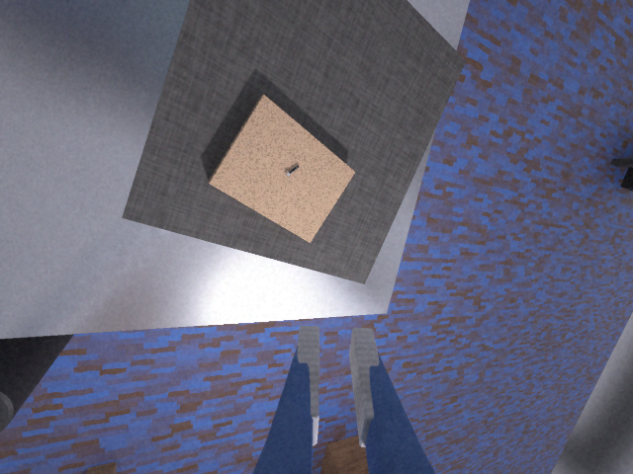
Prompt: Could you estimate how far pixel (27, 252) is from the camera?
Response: 0.295 m

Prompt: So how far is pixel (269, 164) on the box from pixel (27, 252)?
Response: 0.293 m

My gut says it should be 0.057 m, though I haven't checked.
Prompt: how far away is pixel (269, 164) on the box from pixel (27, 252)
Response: 0.293 m

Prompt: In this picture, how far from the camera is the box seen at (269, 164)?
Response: 0.338 m

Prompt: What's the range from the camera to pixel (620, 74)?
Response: 1.669 m

